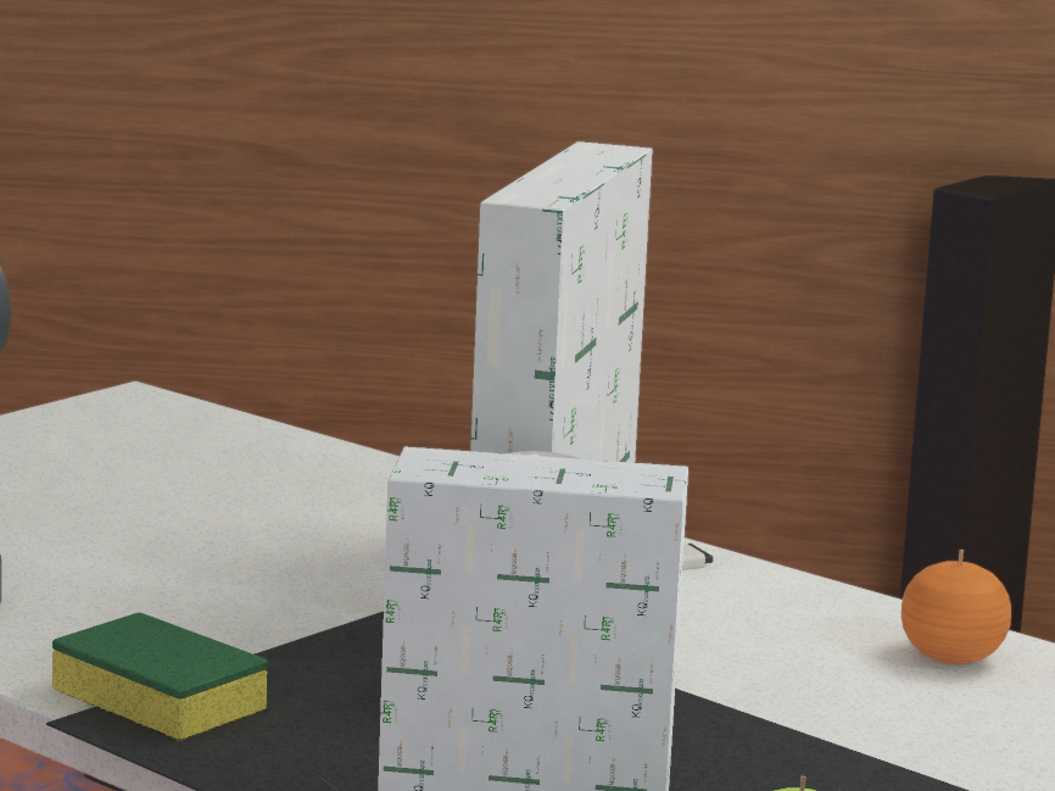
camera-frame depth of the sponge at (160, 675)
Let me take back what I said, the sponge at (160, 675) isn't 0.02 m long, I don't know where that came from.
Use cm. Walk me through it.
True span ≈ 12.8 cm
Edge pixels: (58, 638), (257, 712)
Apparent span = √((257 − 58)² + (712 − 638)²) = 212 px
Focal length ≈ 2940 px
Distance from the camera = focal length × true span ÷ apparent span = 2940 × 12.8 ÷ 212 = 177.5 cm
